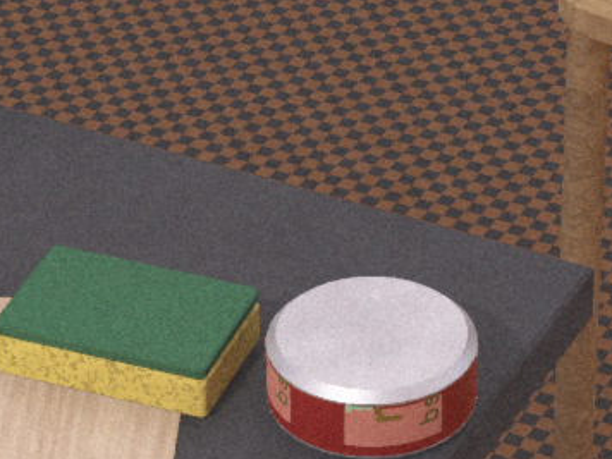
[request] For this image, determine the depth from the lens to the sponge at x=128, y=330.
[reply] Approx. 1.35 m.
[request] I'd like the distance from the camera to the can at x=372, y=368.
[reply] Approx. 1.31 m.
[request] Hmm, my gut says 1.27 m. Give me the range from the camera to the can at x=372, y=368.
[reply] Approx. 1.31 m.
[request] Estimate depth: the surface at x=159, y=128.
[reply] Approx. 2.87 m.
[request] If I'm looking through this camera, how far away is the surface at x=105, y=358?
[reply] Approx. 1.34 m.
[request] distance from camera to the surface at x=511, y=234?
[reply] Approx. 2.73 m.
